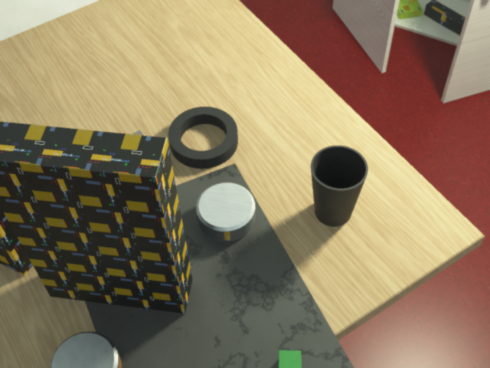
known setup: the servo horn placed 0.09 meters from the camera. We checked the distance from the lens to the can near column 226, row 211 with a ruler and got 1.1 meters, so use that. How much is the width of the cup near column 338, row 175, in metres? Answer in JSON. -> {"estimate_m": 0.08}
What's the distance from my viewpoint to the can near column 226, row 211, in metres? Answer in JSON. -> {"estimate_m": 1.1}
